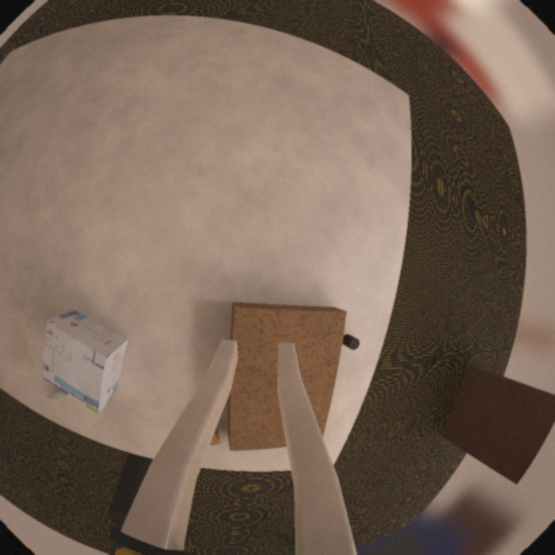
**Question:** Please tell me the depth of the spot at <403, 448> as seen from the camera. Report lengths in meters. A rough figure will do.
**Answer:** About 1.6 m.

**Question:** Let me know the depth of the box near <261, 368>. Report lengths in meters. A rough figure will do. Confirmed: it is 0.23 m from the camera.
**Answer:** 0.23 m.

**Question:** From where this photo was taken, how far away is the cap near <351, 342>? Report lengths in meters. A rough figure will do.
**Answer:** About 0.27 m.

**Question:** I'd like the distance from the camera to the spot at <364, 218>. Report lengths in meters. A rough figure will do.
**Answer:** About 0.29 m.

